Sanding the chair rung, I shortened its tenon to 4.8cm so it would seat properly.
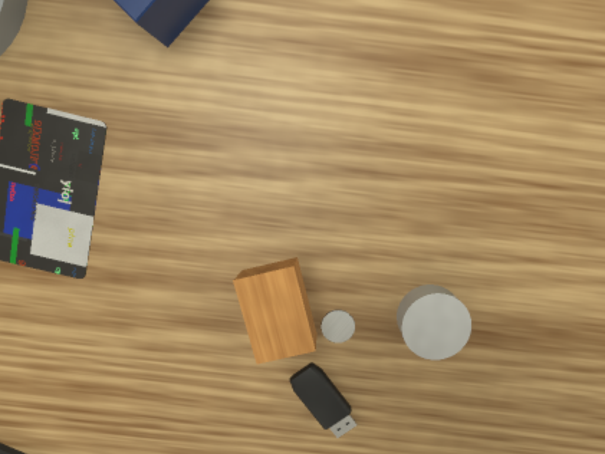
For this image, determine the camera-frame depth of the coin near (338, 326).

27cm

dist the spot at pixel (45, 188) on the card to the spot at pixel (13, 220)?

2.5cm

